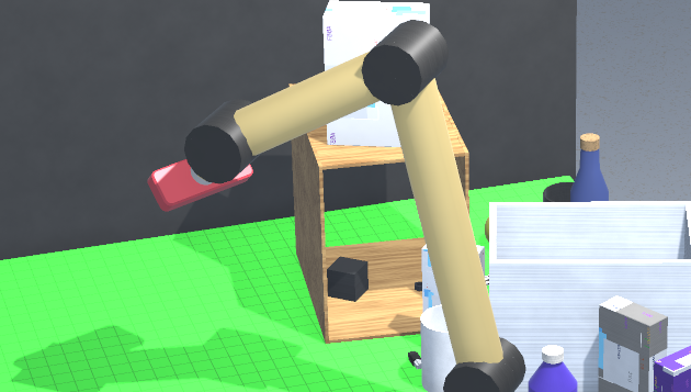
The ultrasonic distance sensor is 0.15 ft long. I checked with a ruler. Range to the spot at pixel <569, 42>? about 15.1 ft
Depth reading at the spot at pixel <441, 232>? about 12.4 ft
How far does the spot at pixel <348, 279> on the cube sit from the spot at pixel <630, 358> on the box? about 1.8 ft
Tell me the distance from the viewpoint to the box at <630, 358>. about 12.8 ft
